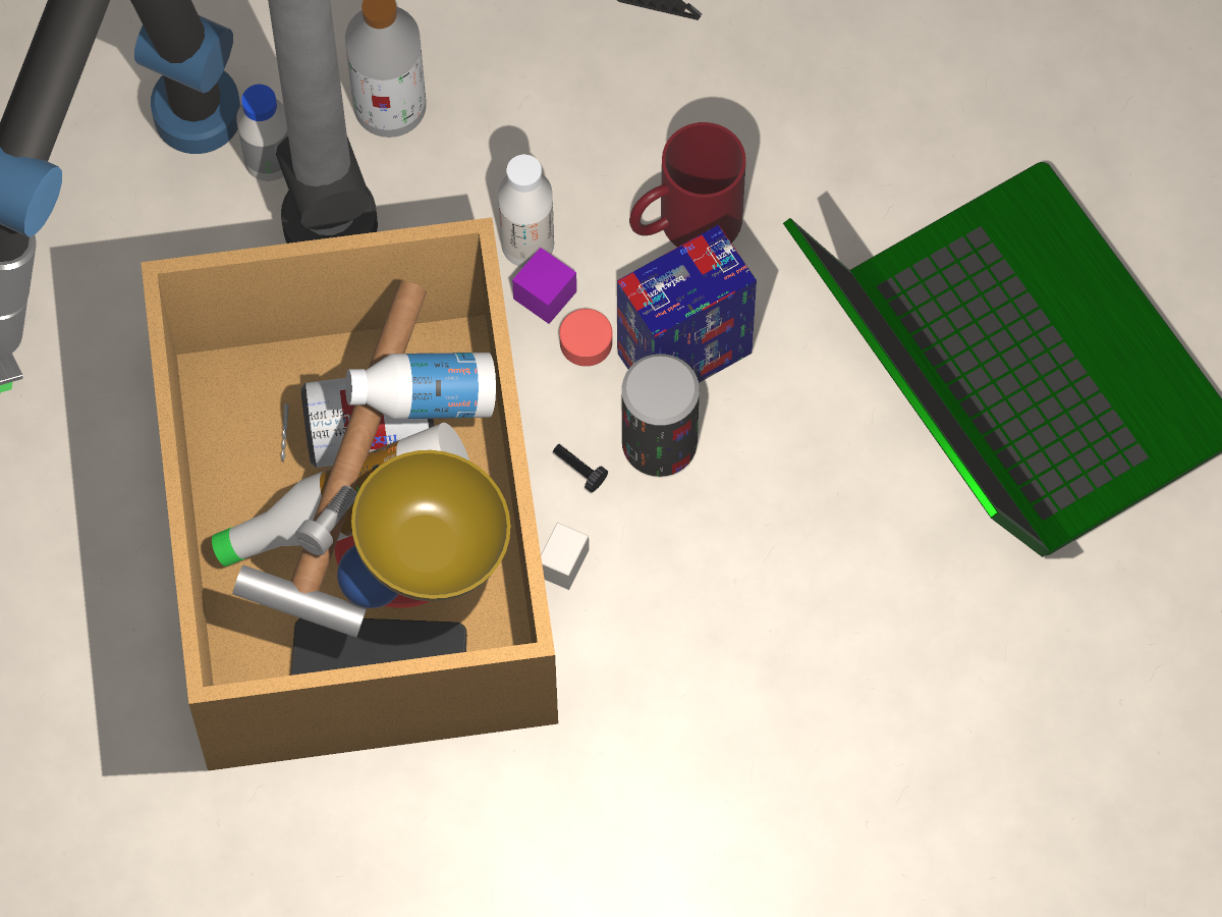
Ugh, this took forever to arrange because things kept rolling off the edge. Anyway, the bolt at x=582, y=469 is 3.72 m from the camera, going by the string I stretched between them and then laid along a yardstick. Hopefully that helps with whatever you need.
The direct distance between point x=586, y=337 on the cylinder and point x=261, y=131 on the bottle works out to 0.34 m.
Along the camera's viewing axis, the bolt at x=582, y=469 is 3.72 m out.
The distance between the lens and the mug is 3.84 m.
